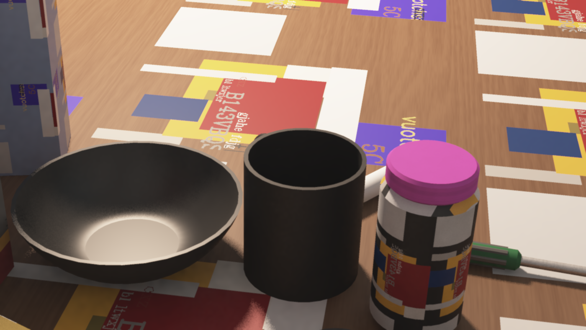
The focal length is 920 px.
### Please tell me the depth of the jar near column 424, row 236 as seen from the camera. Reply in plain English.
Measured from the camera, the jar near column 424, row 236 is 546 mm away.

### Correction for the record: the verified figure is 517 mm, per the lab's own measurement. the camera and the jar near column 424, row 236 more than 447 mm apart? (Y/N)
Y

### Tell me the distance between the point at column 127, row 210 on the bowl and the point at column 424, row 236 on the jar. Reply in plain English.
The distance from the point at column 127, row 210 on the bowl to the point at column 424, row 236 on the jar is 245 mm.

